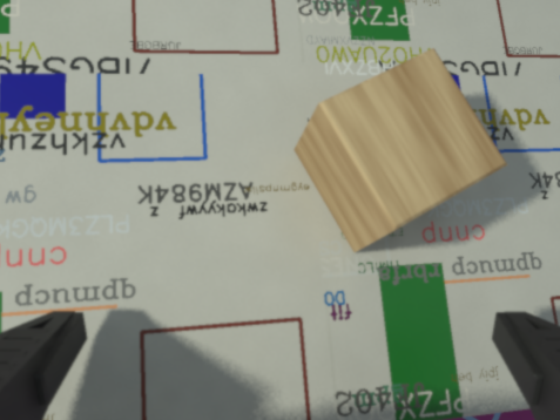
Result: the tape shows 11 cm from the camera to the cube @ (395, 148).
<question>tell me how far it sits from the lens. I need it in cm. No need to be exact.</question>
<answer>11 cm from the camera.</answer>
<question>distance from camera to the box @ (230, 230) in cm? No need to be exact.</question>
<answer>Depth: 13 cm.</answer>
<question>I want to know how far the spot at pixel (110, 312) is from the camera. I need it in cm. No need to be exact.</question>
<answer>The depth is 12 cm.</answer>
